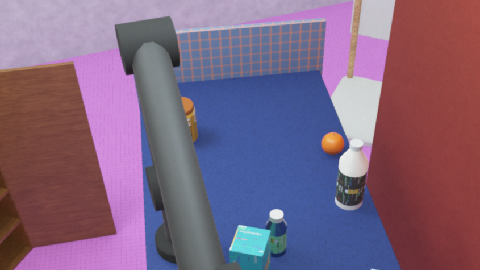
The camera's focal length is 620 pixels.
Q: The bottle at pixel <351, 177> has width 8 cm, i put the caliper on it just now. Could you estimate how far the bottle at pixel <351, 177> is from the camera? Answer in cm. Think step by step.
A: Actual size ~ 8.0 cm, as given
Opposite edges: (338, 172), (365, 176)
Apparent size = sqrt((365 - 338)**2 + (176 - 172)**2) = 27 px
Depth = focal length * actual size / apparent size = 620 * 8.0 / 27 = 183.7 cm
